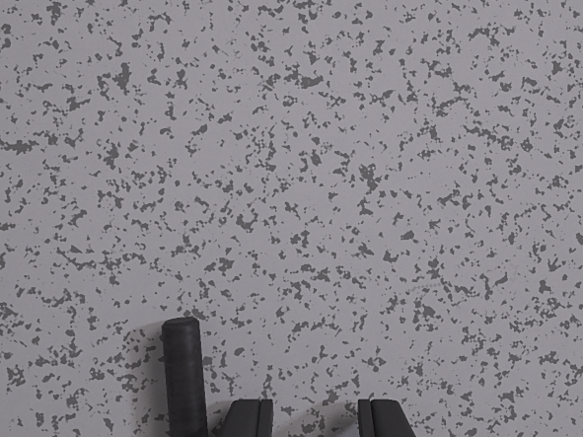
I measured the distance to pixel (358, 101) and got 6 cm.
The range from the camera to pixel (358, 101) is 6 cm.
